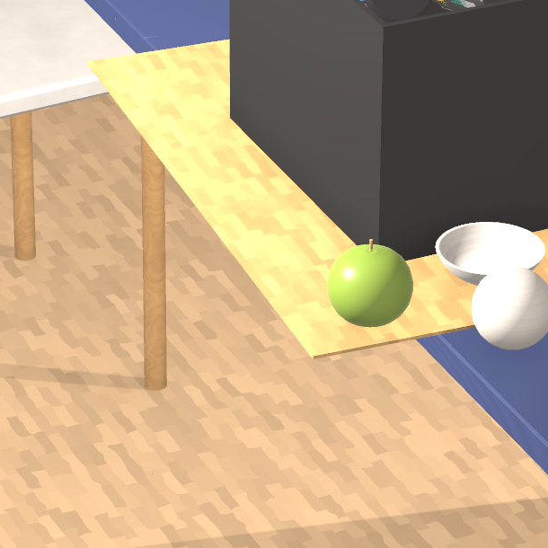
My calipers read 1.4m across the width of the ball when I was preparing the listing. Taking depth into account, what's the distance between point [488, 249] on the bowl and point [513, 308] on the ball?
Around 0.17m
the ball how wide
That 1.4m doesn't fit this picture. I'd estimate 0.07m.
